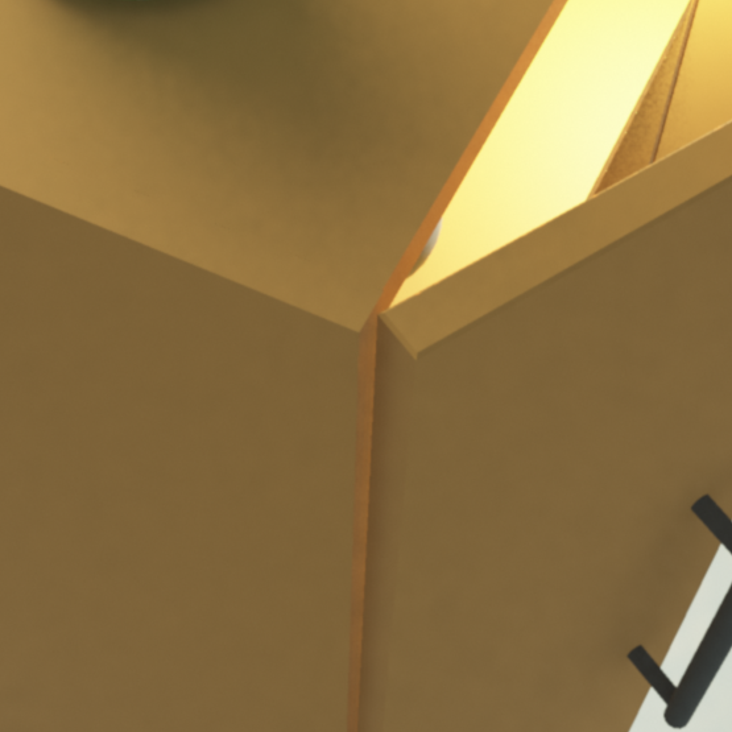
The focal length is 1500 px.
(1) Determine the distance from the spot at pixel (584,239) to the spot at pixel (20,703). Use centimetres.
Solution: 45.4 cm.
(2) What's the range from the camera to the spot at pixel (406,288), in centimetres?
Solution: 53.3 cm.
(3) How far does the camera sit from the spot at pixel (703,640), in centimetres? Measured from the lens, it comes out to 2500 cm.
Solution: That 2500 cm doesn't fit this picture. I'd estimate 55.7 cm.
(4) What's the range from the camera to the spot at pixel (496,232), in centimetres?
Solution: 54.7 cm.
